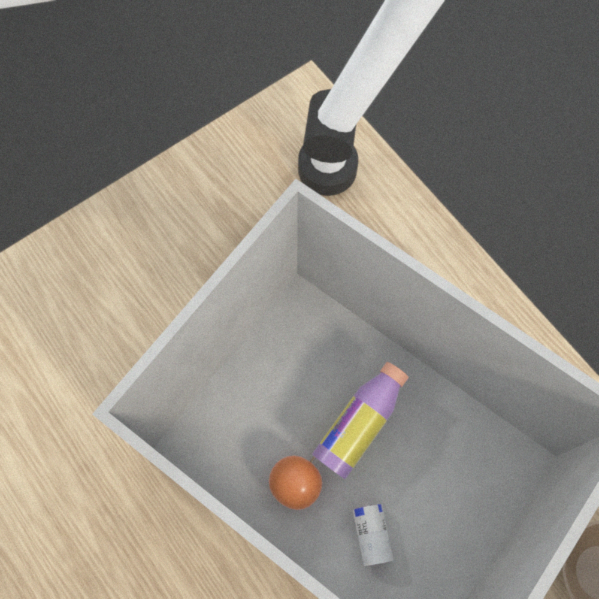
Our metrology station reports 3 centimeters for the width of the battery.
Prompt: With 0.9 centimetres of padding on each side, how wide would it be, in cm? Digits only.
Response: 4.8

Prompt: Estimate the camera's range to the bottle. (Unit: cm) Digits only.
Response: 75.9

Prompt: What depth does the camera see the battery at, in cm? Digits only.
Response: 75.8

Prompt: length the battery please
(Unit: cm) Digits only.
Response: 5.7

